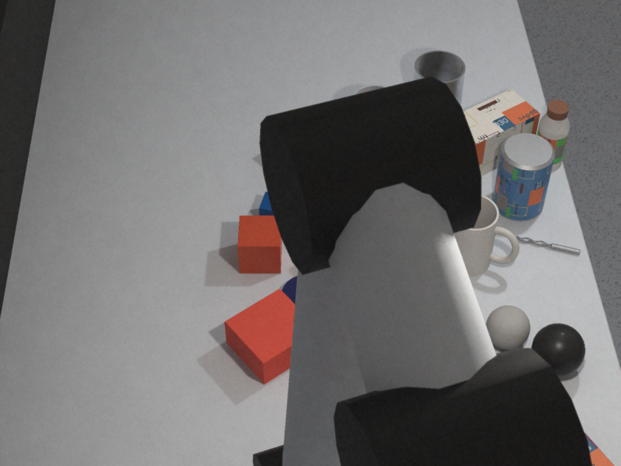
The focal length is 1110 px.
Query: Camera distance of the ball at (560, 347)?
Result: 137.8 cm.
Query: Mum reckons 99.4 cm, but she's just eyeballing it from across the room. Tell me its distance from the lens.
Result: The depth is 137.8 cm.
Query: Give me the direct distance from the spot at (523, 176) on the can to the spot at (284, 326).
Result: They're about 39.7 cm apart.
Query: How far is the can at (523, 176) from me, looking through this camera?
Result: I'd estimate 153.2 cm.
